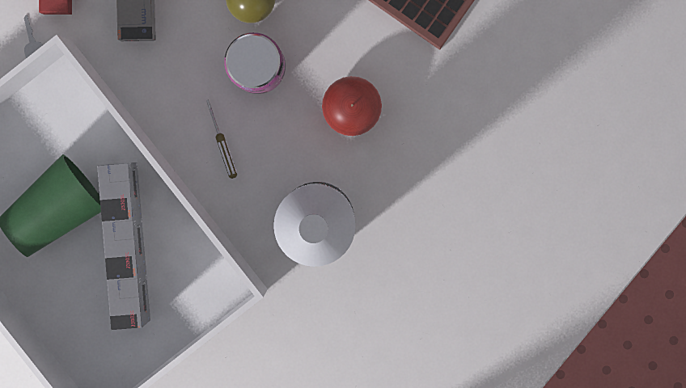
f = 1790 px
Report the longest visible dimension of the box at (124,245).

Somewhere around 0.19 m.

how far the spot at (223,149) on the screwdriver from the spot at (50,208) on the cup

That's roughly 0.22 m.

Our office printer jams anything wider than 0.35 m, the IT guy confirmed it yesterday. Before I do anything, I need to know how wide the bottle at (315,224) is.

Maybe 0.09 m.

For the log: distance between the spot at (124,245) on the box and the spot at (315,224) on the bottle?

0.31 m or so.

